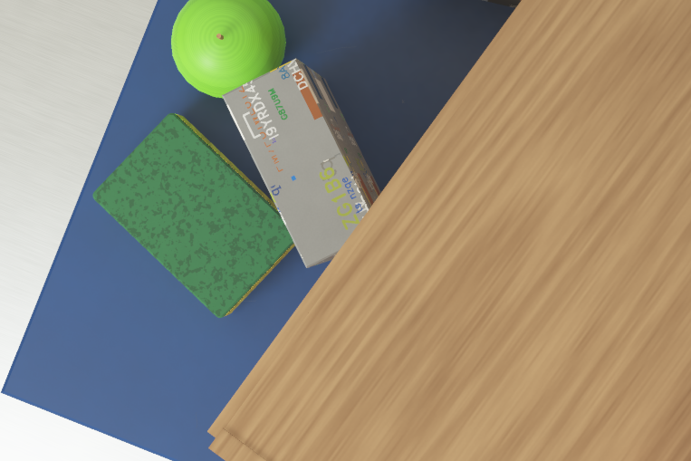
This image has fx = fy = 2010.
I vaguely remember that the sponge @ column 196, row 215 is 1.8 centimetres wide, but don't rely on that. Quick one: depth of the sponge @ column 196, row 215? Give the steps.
Actual span ≈ 6.5 cm
Edges: (156, 258), (239, 171)
Span in pixels = √((239 - 156)² + (258 - 171)²) = 120 px
Distance = focal length × actual span / span in pixels = 2010 × 6.5 / 120 = 108.9 cm
